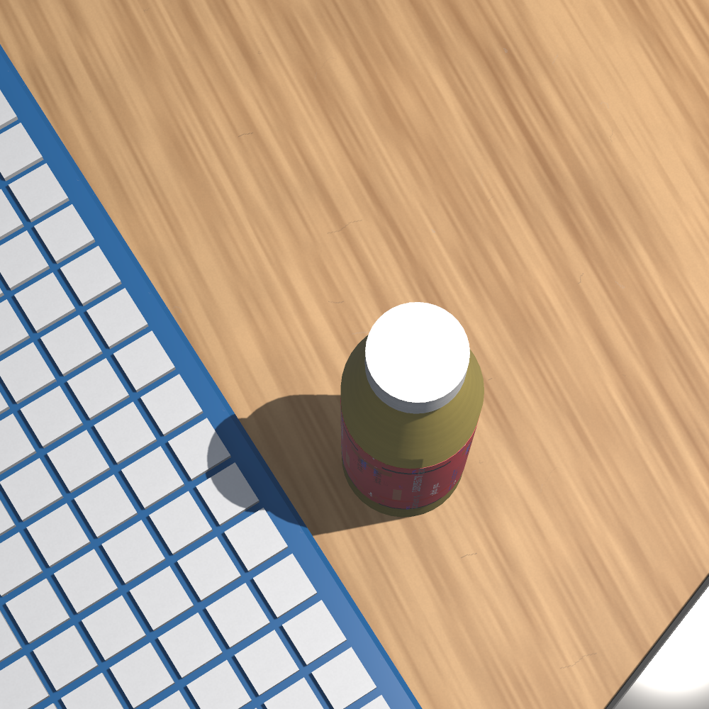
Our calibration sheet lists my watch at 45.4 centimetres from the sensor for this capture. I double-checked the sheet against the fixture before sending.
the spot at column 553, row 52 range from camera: 68.6 centimetres.
